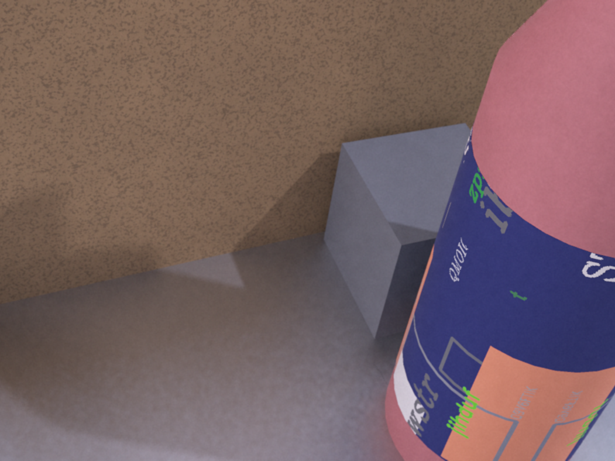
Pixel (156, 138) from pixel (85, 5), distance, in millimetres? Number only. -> 49
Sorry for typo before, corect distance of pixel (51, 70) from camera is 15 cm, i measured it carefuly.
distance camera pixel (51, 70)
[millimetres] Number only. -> 150
